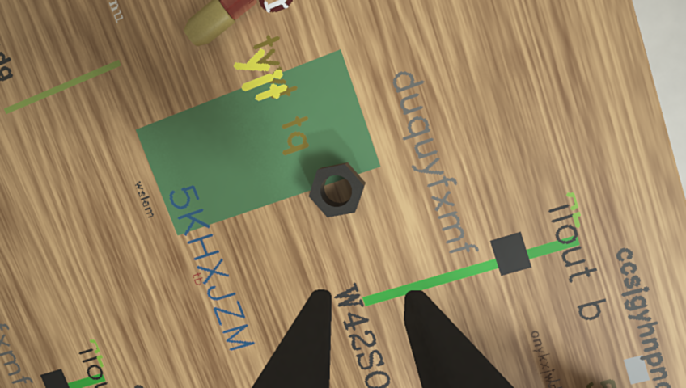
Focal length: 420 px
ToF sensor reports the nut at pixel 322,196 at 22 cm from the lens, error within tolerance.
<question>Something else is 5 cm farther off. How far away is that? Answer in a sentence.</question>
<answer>Going by the figure you gave, it's 27 cm.</answer>
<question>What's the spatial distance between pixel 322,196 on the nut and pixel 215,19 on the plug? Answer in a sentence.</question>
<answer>Measured in 3D, the distance from pixel 322,196 on the nut to pixel 215,19 on the plug is 10.5 cm.</answer>
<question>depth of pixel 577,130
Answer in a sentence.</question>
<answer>Measured from the camera, pixel 577,130 is 21.2 cm away.</answer>
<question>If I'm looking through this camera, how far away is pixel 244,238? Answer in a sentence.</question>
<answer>The range from the camera to pixel 244,238 is 24.1 cm.</answer>
